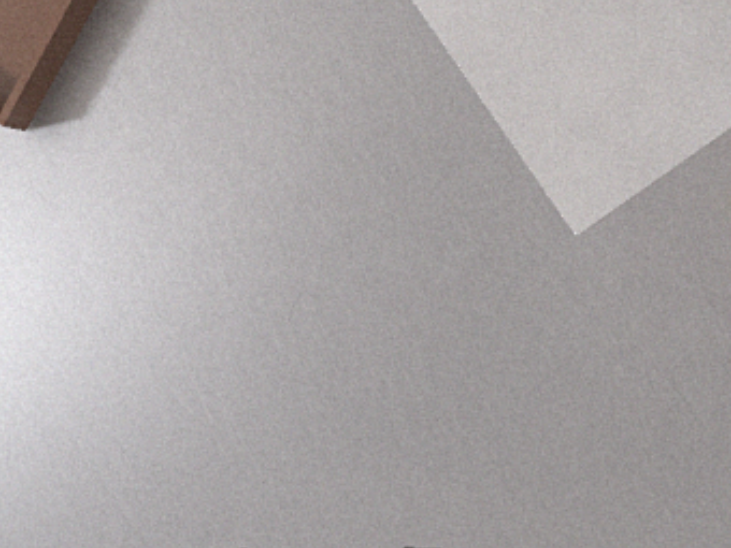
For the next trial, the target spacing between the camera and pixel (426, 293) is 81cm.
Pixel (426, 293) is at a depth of 24.1cm.
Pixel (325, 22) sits 23cm from the camera.
